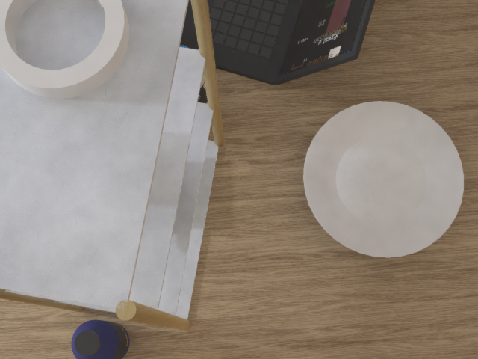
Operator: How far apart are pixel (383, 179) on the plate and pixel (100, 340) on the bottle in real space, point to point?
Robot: 47.3 cm
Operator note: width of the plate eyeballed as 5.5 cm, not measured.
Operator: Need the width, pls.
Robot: 23.5 cm
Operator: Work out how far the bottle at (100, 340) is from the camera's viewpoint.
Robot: 89.5 cm
